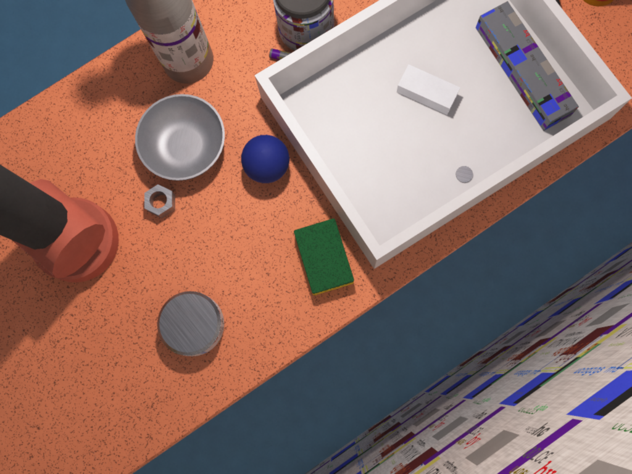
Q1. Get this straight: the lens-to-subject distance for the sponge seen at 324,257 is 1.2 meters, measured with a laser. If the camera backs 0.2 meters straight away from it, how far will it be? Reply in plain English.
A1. It works out to 1.4 meters.

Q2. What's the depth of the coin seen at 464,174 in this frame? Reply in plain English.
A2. Depth: 1.245 meters.

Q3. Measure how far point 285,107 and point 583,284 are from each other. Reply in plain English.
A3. Straight line: 1.177 meters.

